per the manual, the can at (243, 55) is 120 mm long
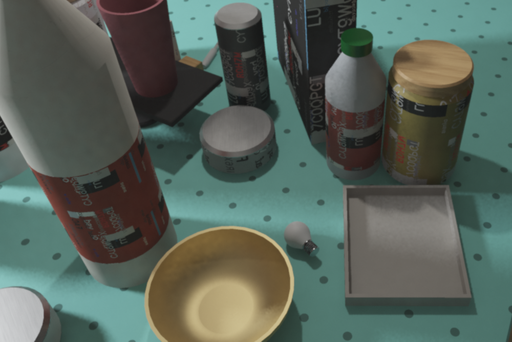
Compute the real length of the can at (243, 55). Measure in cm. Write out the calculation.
Actual span ≈ 12.0 cm (given)
Answer: 12.0 cm
